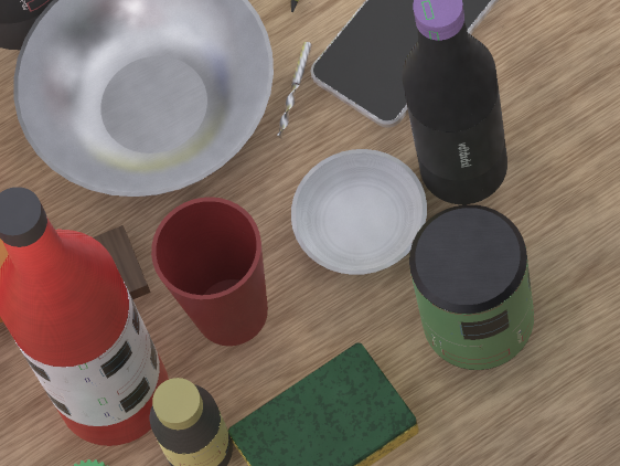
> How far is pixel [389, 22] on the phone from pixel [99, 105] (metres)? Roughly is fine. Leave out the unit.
0.2
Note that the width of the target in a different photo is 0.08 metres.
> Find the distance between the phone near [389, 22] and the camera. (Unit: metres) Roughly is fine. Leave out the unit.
1.9
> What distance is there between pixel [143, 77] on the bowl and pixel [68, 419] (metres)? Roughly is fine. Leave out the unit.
0.3
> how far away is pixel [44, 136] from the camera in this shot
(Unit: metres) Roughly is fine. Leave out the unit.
1.9
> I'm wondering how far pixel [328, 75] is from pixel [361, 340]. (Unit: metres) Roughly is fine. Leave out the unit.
0.2
